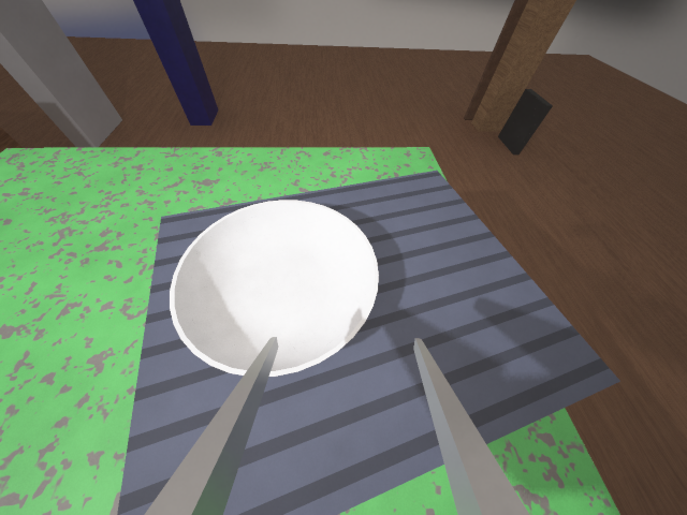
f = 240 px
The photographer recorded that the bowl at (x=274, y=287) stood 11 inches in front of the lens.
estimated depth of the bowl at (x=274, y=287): 11 inches.
